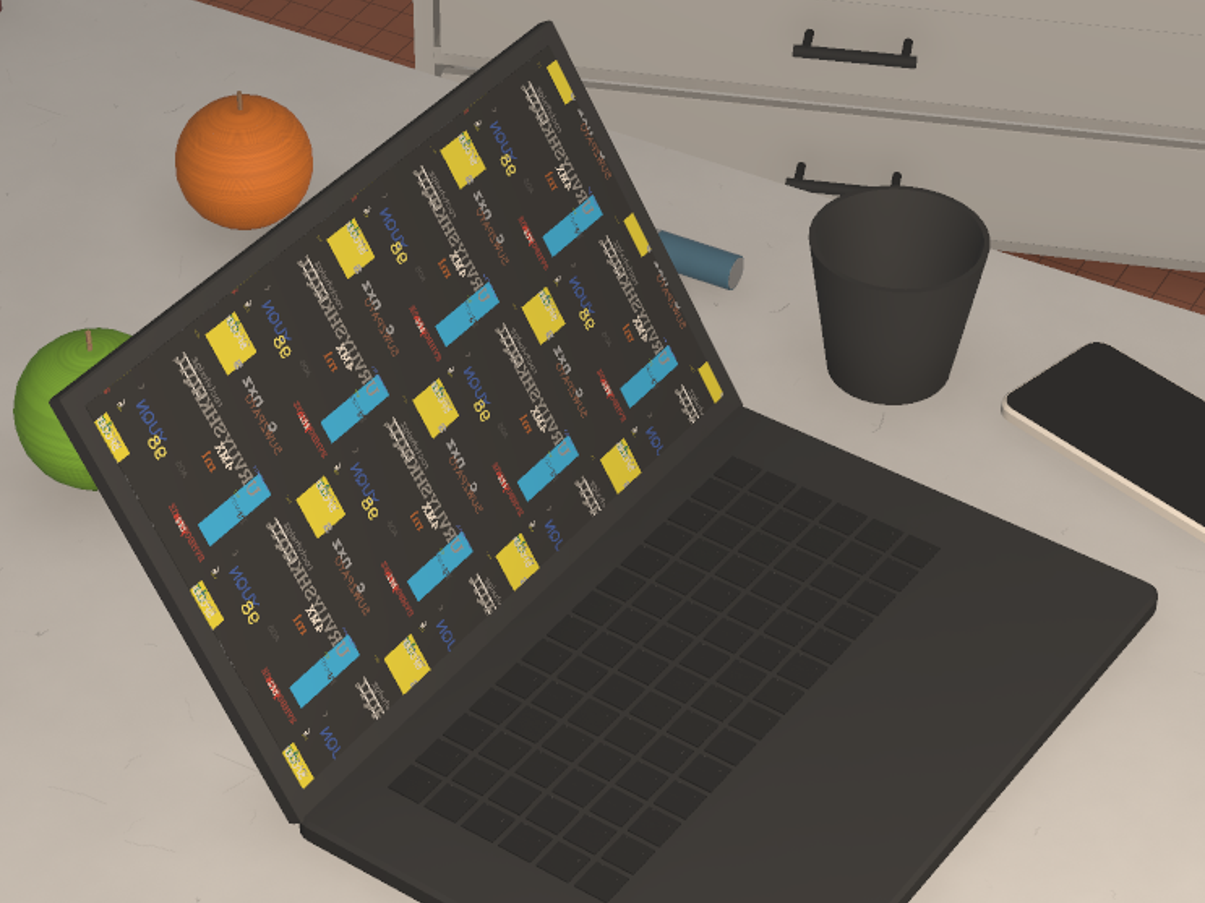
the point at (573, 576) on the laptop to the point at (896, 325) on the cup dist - 0.2 m
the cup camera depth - 1.54 m
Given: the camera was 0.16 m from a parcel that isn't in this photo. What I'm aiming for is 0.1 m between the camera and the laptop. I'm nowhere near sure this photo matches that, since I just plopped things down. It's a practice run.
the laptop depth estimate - 1.48 m
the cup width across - 0.08 m
